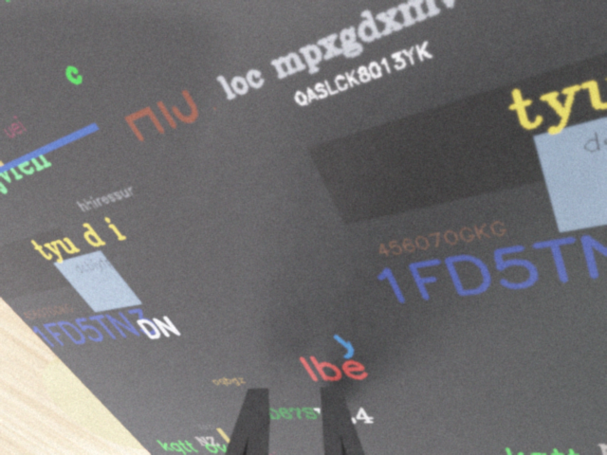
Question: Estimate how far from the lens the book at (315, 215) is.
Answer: Its depth is about 2.8 in.

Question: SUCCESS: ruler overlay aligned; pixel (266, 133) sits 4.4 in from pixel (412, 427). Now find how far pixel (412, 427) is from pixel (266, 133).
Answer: I get 4.4 in.

